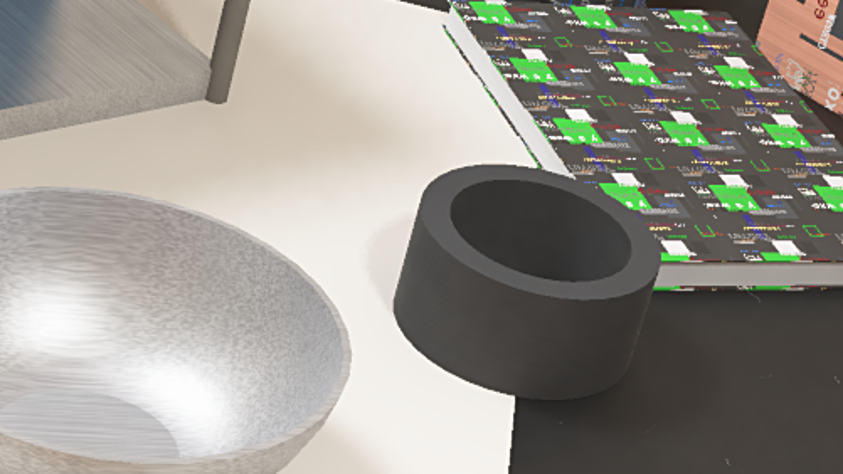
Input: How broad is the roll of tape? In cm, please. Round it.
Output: Around 10 cm.
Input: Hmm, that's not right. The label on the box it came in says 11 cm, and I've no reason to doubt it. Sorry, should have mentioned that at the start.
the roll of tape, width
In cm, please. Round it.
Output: 11 cm.
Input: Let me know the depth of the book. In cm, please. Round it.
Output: Around 149 cm.
